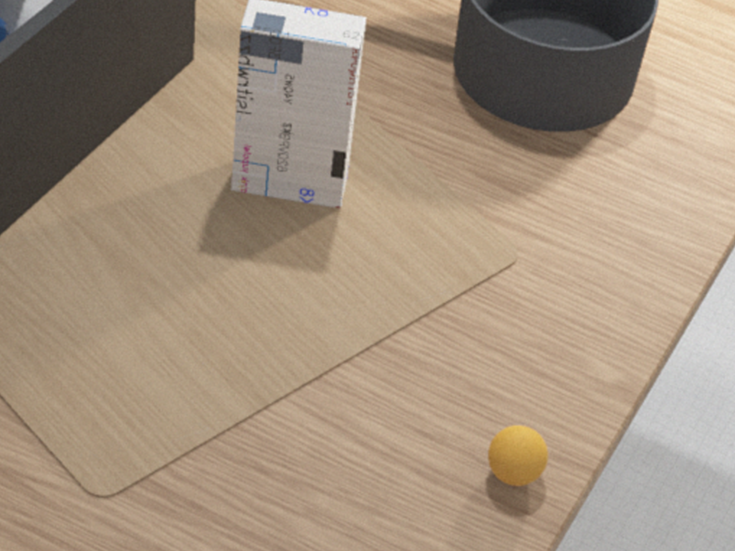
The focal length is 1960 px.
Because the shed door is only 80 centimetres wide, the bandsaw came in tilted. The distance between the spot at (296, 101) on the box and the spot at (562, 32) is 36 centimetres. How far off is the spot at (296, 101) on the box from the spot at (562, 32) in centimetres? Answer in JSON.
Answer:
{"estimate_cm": 36}
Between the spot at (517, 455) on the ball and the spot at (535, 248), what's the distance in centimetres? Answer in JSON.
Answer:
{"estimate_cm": 25}
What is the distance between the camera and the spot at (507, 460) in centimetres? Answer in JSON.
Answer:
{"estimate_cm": 141}
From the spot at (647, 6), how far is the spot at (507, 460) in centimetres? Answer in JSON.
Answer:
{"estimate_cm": 51}
